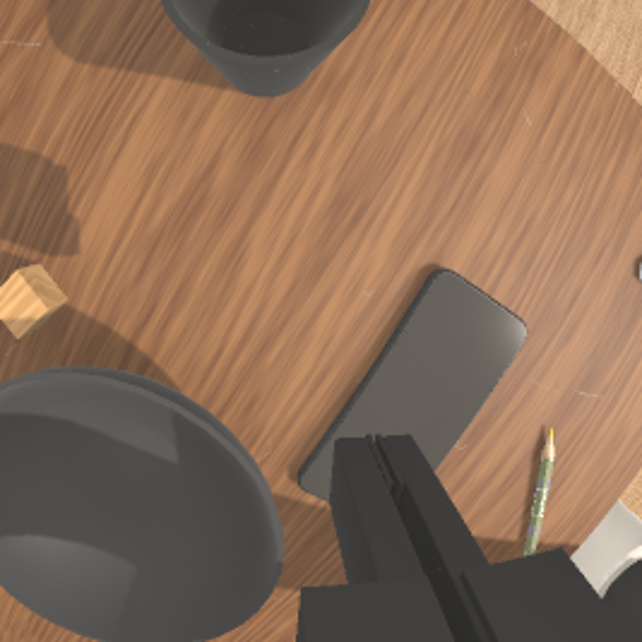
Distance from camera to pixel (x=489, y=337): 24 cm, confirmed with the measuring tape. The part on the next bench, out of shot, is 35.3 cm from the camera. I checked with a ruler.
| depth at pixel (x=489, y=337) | 24 cm. |
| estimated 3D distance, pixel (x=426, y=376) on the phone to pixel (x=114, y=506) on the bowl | 19.3 cm. |
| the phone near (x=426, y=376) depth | 24.1 cm. |
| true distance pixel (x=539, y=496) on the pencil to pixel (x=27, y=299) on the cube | 32 cm. |
